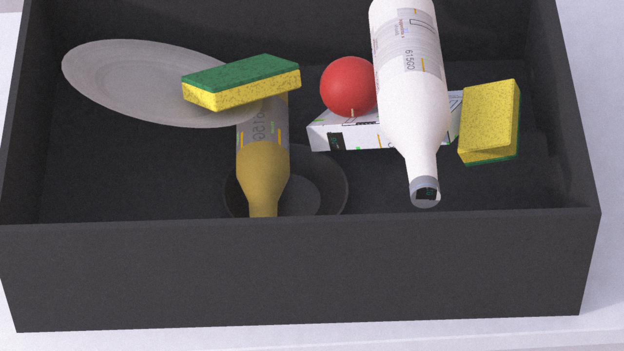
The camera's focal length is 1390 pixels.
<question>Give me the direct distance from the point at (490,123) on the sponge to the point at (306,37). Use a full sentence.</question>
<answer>Between the point at (490,123) on the sponge and the point at (306,37), the distance is 0.3 meters.</answer>
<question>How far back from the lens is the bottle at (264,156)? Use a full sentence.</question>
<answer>The distance between the lens and the bottle at (264,156) is 1.53 meters.</answer>
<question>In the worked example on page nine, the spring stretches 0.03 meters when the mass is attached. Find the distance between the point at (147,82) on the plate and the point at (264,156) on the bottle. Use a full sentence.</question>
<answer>The distance from the point at (147,82) on the plate to the point at (264,156) on the bottle is 0.16 meters.</answer>
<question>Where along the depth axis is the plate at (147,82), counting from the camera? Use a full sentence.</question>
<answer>The z-distance from the camera to the plate at (147,82) is 1.57 meters.</answer>
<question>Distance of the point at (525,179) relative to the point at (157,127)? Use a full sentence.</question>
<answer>The segment joining the point at (157,127) and the point at (525,179) has a length of 0.44 meters.</answer>
